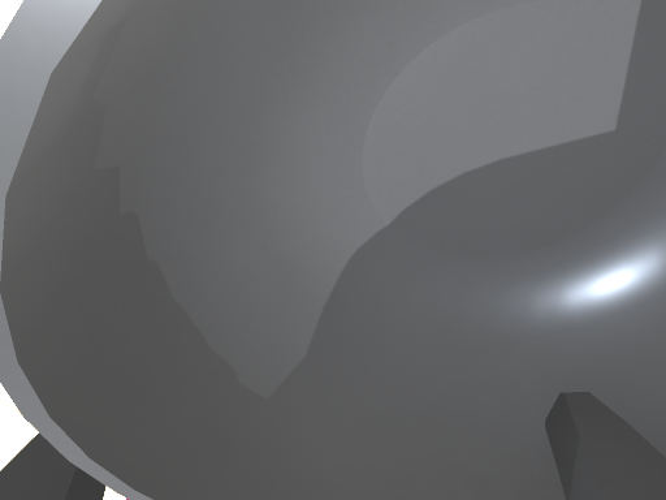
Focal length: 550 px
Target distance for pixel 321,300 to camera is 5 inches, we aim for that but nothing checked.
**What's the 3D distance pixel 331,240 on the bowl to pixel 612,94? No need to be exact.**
2 inches.

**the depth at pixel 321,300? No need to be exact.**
4 inches.

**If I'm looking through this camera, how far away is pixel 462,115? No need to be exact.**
4 inches.

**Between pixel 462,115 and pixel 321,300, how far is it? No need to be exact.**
2 inches.

